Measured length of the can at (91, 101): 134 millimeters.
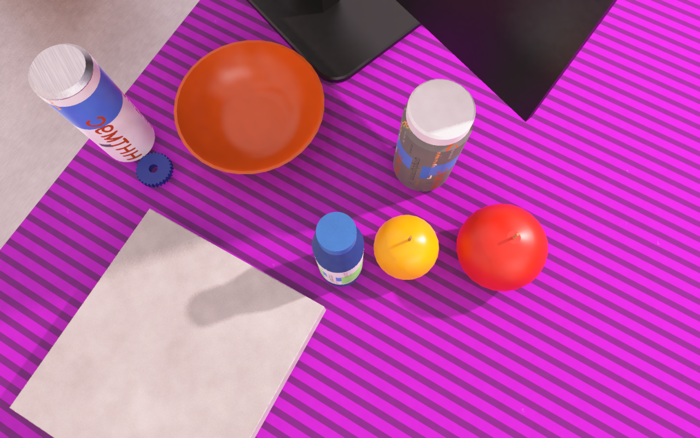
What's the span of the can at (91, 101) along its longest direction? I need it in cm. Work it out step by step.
Real size = 13.4 cm, as given
So the length is 13.4 cm.
